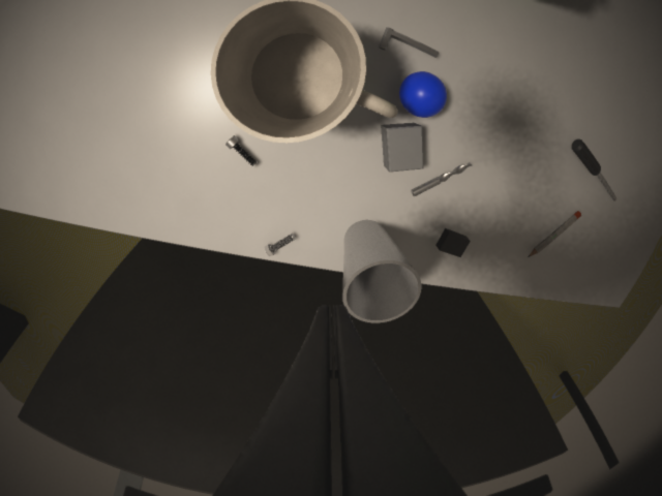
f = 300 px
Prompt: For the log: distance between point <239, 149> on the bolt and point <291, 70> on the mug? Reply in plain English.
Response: They're about 87 millimetres apart.

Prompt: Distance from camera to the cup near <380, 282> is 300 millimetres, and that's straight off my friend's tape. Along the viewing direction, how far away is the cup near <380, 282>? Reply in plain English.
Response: 300 millimetres.

